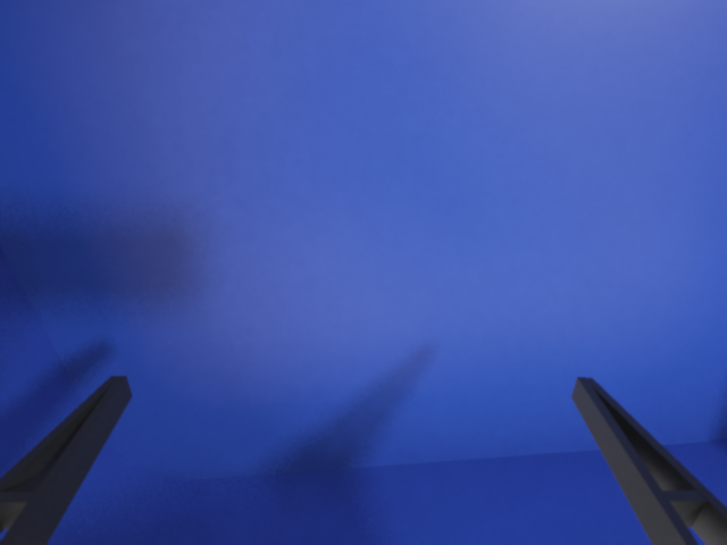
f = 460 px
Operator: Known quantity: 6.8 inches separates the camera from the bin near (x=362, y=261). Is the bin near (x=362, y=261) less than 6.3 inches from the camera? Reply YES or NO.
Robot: NO
